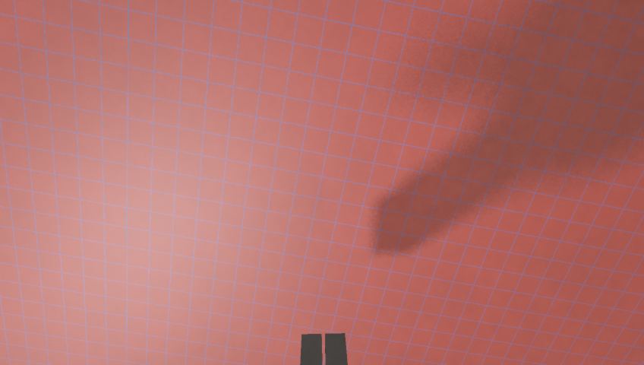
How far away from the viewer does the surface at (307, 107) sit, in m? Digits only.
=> 0.138
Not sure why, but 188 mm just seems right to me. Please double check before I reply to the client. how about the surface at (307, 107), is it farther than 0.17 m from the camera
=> No
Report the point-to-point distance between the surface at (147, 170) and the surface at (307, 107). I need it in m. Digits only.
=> 0.064
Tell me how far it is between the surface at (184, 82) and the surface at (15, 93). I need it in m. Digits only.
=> 0.059
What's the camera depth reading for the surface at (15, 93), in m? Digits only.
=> 0.137
